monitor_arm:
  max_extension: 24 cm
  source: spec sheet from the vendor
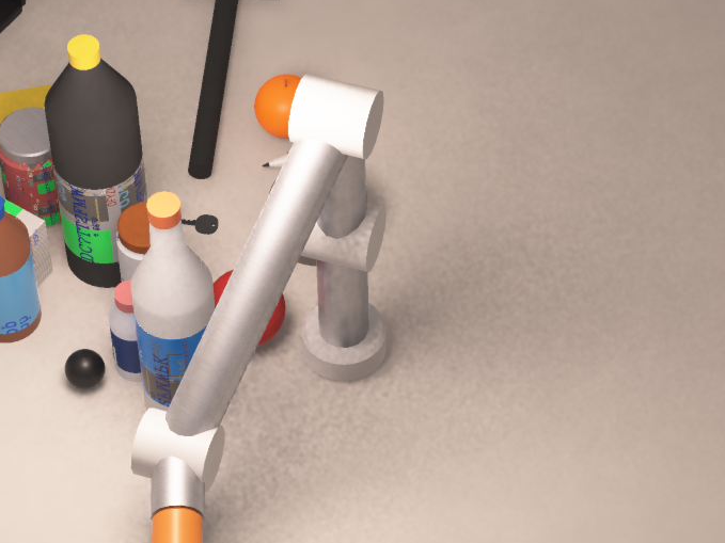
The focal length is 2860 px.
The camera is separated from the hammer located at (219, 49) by 303 cm.
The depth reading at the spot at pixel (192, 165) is 294 cm.
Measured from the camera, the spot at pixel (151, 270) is 260 cm away.
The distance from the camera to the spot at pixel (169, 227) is 255 cm.
